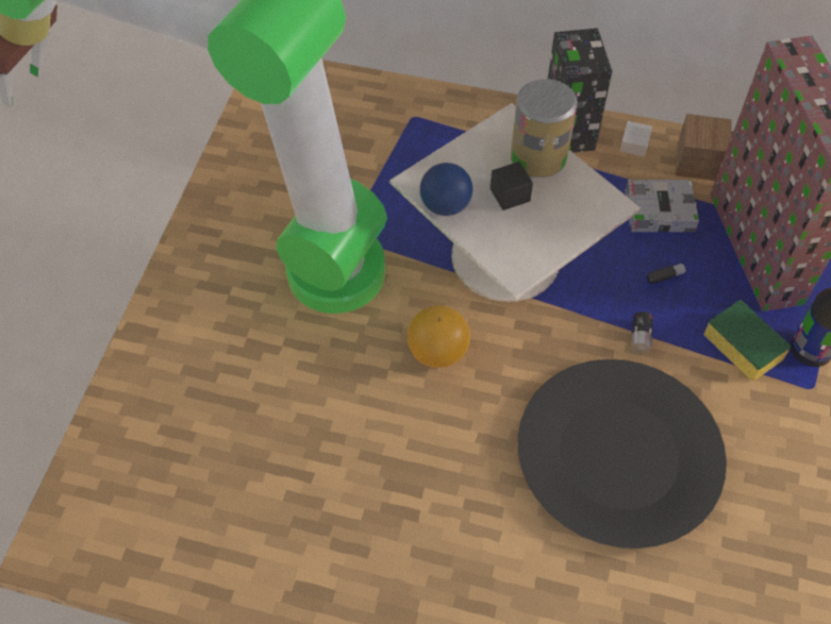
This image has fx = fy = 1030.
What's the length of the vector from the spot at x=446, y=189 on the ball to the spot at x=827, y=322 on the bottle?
Straight line: 0.5 m.

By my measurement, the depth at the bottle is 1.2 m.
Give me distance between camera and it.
The camera is 1.2 m from the bottle.

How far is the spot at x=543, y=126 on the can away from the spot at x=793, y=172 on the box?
Straight line: 0.3 m.

